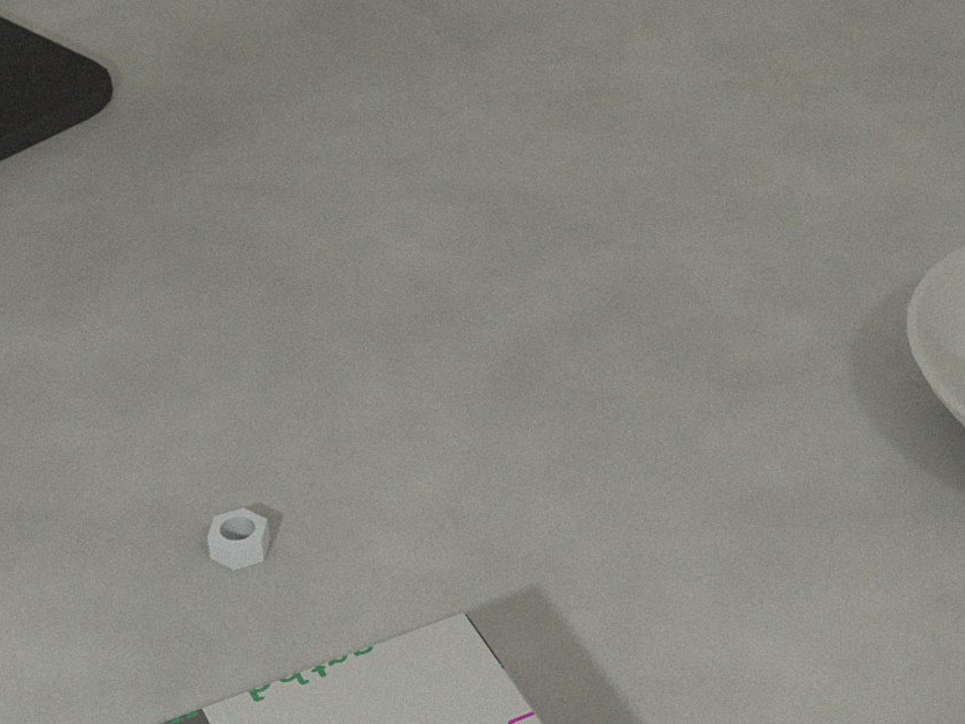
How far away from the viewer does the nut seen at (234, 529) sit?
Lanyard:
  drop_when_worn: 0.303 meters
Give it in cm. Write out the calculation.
Real span ≈ 1.7 cm
Edge pixels: (209, 543), (268, 534)
Apparent span = √((268 - 209)² + (543 - 534)²) = 60 px
Focal length ≈ 1800 px
Distance = focal length · real span / apparent span = 1800 · 1.7 / 60 = 51.0 cm
